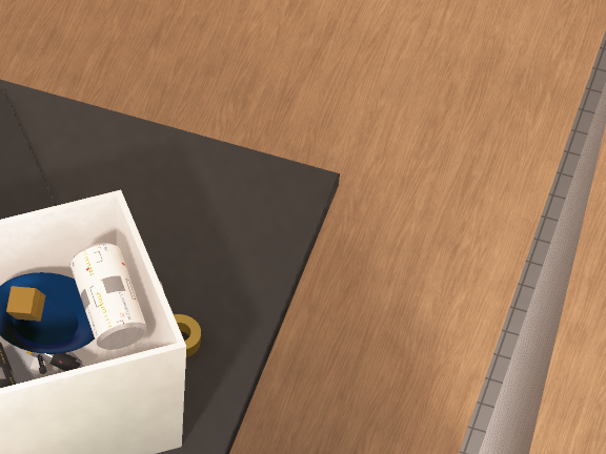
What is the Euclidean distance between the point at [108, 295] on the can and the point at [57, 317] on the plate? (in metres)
0.11 m
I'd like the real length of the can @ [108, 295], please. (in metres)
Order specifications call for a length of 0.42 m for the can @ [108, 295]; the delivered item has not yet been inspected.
0.13 m
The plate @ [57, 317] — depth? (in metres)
3.45 m
